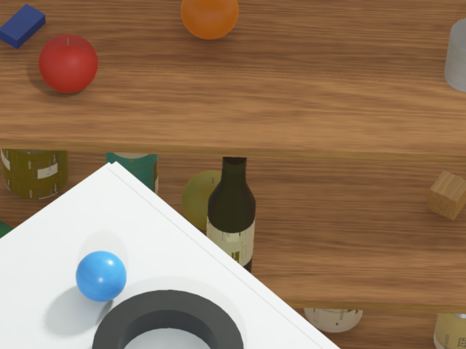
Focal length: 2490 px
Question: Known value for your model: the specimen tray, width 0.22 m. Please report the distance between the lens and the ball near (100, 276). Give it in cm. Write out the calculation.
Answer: Actual span ≈ 3.9 cm
Opposite edges: (83, 294), (119, 258)
Span in pixels = √((119 - 83)² + (294 - 258)²) = 51 px
Distance from the camera = focal length × actual span / span in pixels = 2490 × 3.9 / 51 = 190.4 cm
